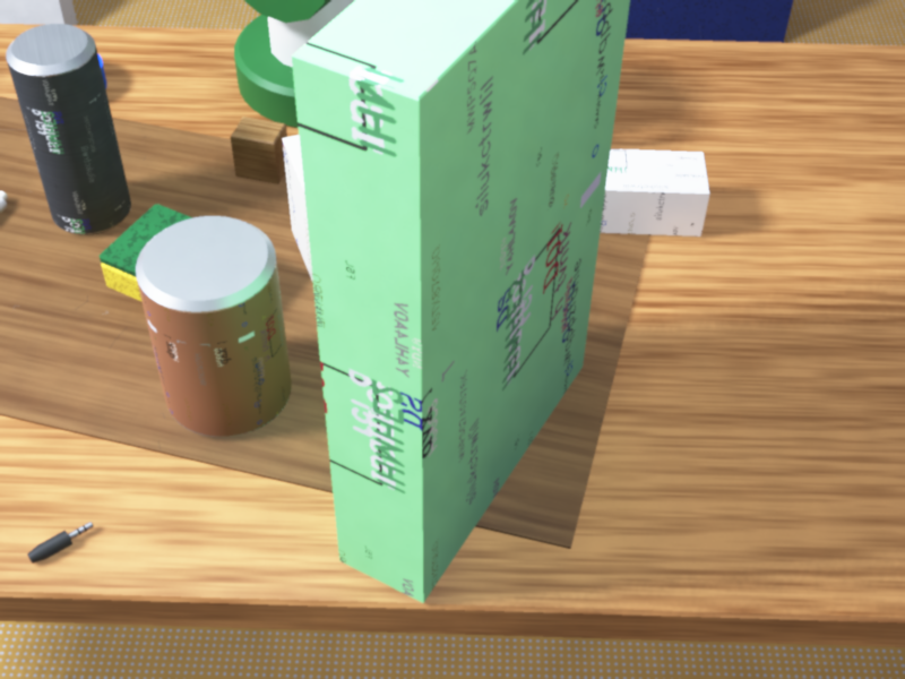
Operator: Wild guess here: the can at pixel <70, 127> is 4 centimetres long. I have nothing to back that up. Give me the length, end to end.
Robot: 13.9 centimetres
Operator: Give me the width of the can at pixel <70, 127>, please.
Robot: 5.2 centimetres
